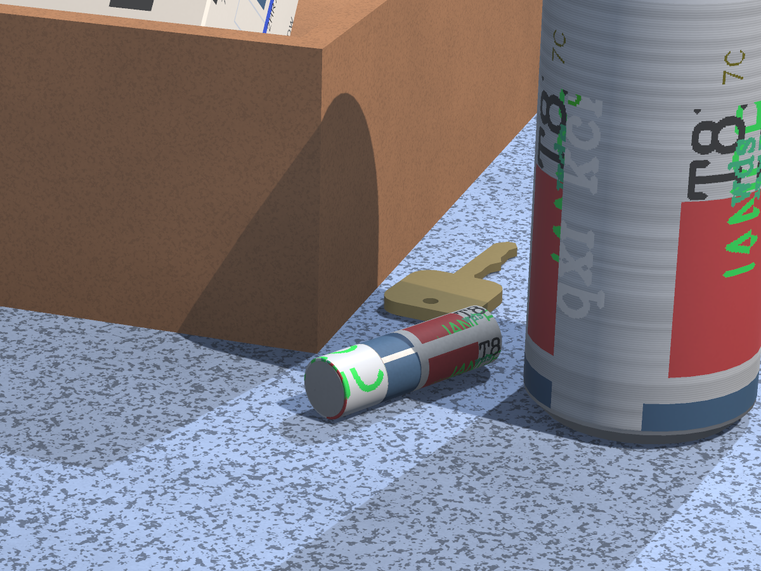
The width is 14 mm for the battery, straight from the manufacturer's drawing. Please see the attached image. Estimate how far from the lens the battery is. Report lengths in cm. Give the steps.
Actual size ≈ 1.4 cm, as given
Edge pixels: (393, 332), (413, 391)
Apparent size = √((413 - 393)² + (391 - 332)²) = 62 px
Focal length ≈ 2380 px
Depth = focal length · actual size / apparent size = 2380 · 1.4 / 62 = 53.7 cm
